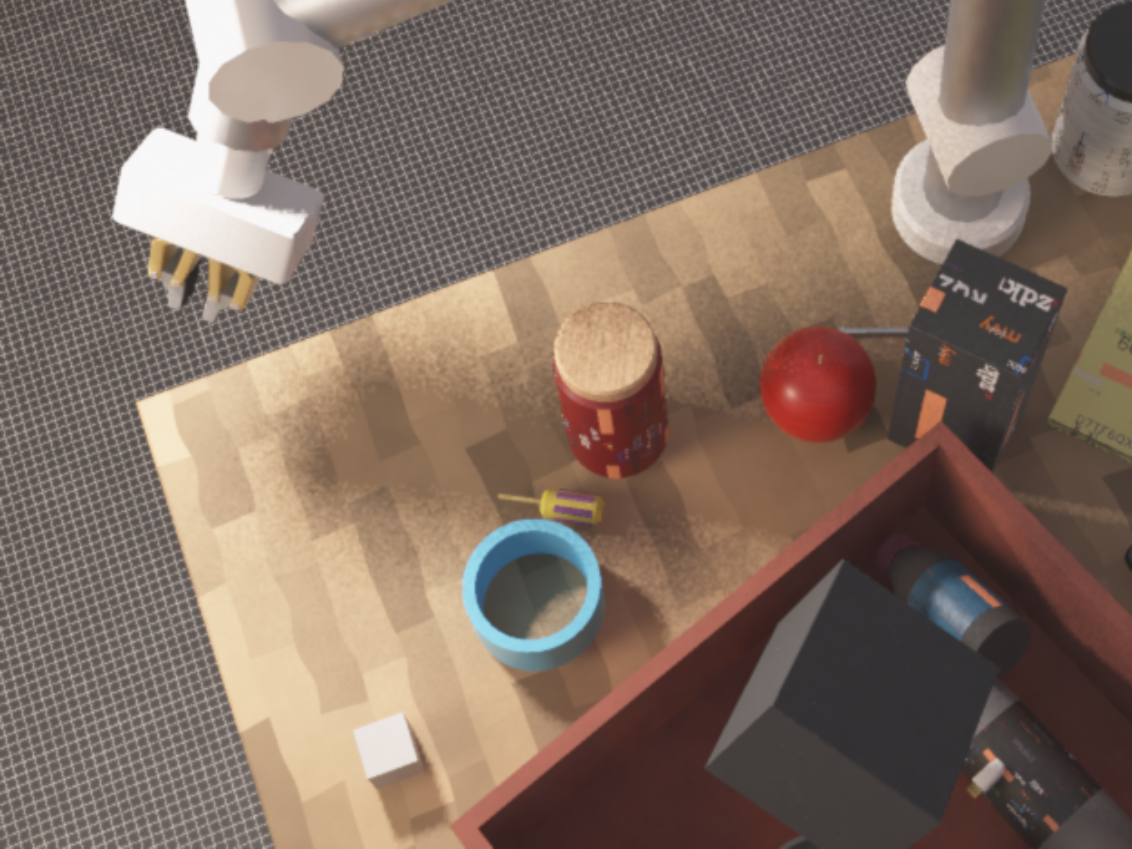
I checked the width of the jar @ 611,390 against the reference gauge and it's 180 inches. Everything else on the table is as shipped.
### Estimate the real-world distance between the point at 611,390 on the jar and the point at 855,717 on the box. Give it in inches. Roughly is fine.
11 inches

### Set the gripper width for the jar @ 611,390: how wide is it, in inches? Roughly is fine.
About 3 inches, going by the photo. Is 180 inches a typo?

